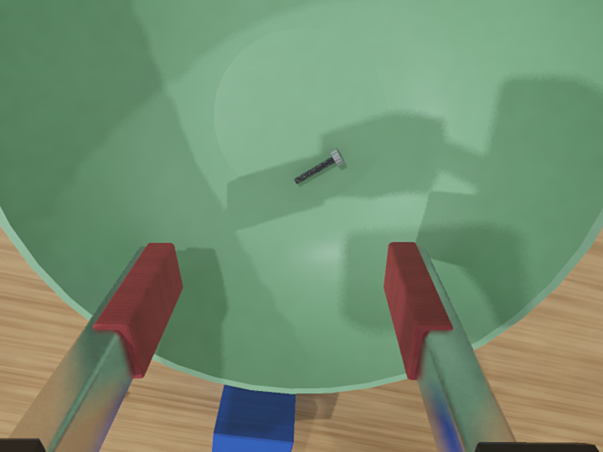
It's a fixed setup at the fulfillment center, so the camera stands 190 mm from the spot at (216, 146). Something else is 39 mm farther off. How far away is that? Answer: 229 mm
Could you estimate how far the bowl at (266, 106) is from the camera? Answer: 180 mm
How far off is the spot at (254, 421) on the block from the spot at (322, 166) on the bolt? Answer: 162 mm
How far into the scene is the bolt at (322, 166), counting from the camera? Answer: 189 mm
